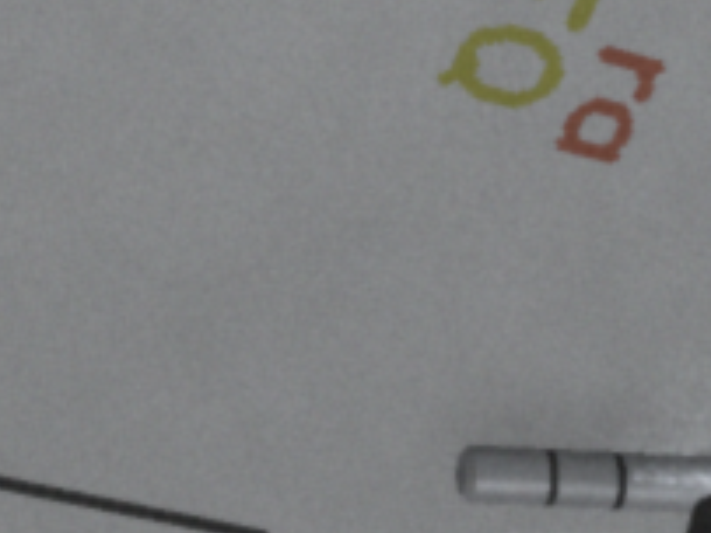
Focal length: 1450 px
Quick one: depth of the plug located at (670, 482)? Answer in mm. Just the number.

163

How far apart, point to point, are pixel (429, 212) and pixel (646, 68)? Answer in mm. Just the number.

25

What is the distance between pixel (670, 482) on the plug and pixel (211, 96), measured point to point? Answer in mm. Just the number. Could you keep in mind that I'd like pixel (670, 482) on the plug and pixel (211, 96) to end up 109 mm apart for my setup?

67

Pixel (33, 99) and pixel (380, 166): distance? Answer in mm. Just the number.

35

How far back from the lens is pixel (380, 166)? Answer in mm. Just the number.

146

